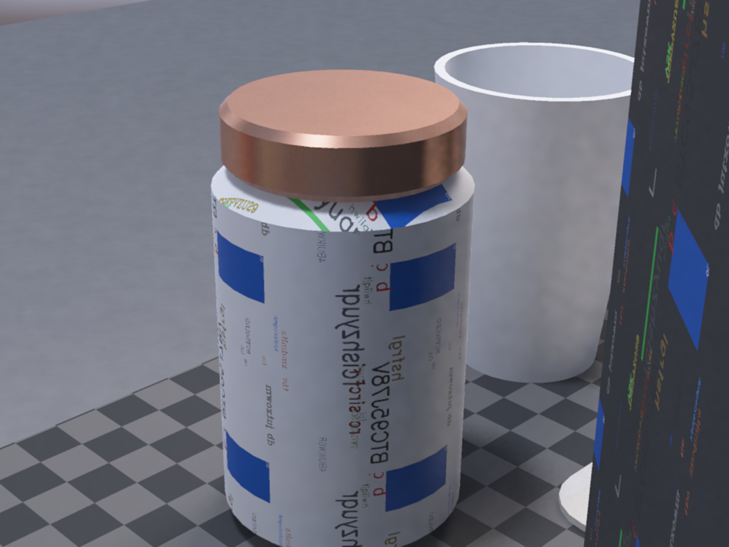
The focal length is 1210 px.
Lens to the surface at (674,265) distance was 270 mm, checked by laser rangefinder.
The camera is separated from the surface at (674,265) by 270 mm.
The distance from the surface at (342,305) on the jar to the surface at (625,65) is 208 mm.
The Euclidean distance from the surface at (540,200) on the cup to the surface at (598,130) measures 34 mm.
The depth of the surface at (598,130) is 446 mm.
